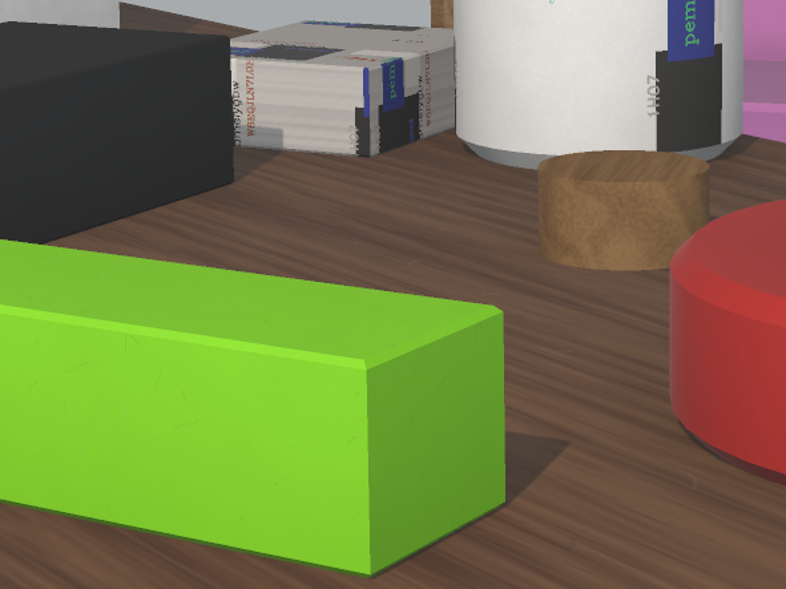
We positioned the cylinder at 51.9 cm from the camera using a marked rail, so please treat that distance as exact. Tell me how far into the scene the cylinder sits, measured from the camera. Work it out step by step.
Depth ≈ 51.9 cm, as given
So the depth is 51.9 cm.
